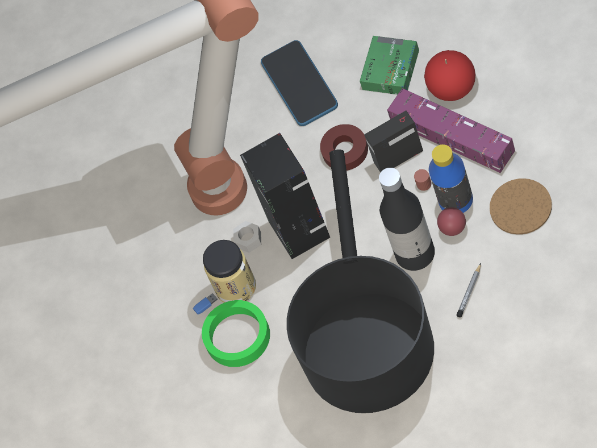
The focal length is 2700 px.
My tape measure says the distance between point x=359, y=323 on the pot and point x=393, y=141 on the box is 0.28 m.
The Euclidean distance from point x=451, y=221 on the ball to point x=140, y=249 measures 0.48 m.
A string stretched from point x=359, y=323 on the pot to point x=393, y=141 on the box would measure 0.28 m.
